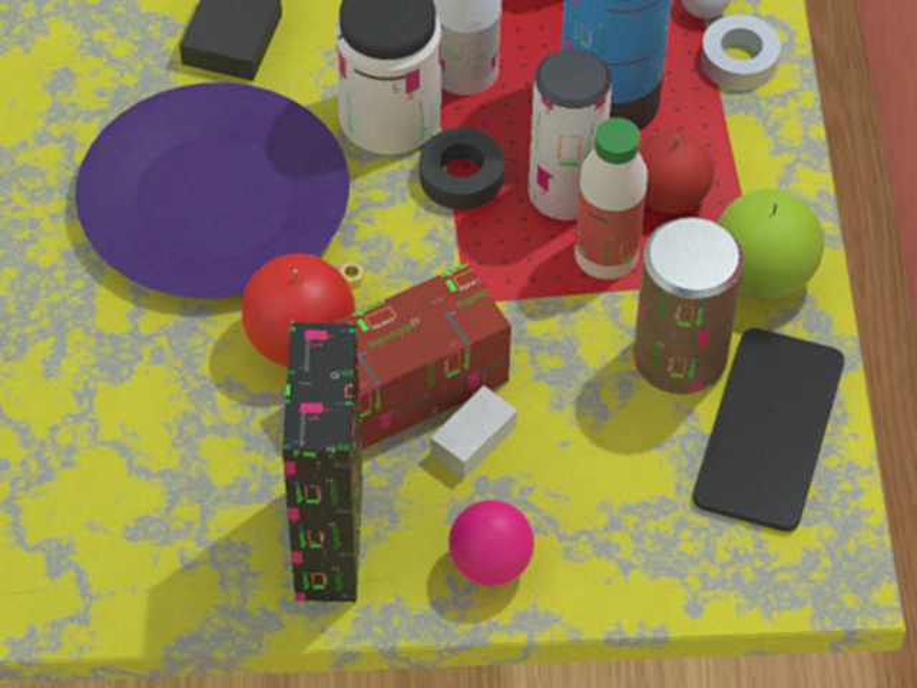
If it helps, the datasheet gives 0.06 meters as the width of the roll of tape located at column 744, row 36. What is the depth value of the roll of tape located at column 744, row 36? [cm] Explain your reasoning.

True span: about 6.0 cm (given)
Edges: (702, 46), (778, 59)
Span in pixels = sqrt((778 - 702)^2 + (59 - 46)^2) = 77 px
Focal length: about 2630 px
Distance = focal length * true span / span in pixels = 2630 * 6.0 / 77 = 204.9 cm
